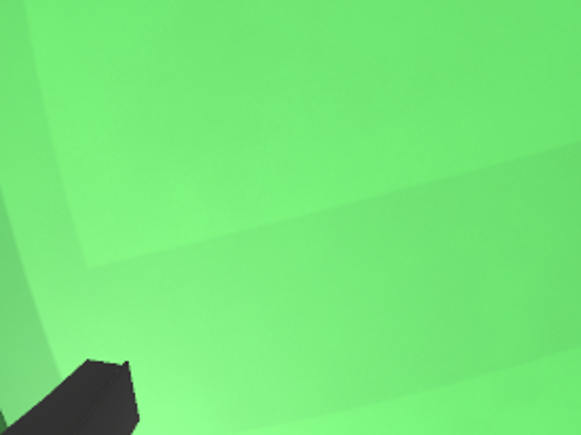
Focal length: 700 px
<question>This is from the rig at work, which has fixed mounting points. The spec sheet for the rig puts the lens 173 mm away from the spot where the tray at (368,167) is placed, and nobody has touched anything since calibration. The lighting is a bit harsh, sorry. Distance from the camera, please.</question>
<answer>173 mm.</answer>
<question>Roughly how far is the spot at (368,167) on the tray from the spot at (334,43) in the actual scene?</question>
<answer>32 mm.</answer>
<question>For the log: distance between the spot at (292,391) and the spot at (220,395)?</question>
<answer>20 mm.</answer>
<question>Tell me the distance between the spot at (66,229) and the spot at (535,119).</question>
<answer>126 mm.</answer>
